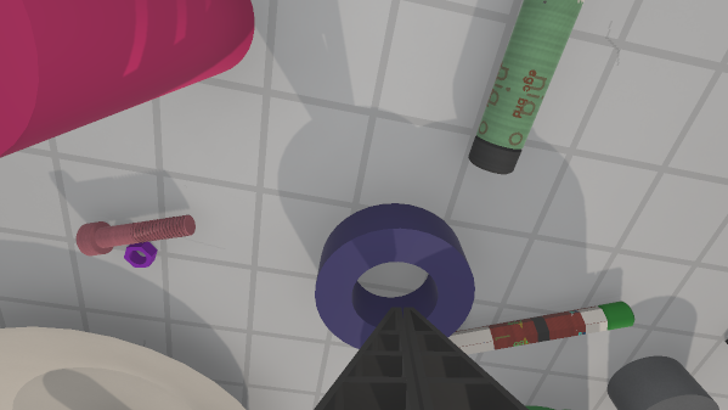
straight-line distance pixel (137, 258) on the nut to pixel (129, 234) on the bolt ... 1.8 centimeters
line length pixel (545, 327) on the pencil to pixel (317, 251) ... 10.2 centimeters
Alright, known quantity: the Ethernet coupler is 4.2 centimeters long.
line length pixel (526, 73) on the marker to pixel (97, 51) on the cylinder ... 10.1 centimeters
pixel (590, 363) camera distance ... 18.1 centimeters
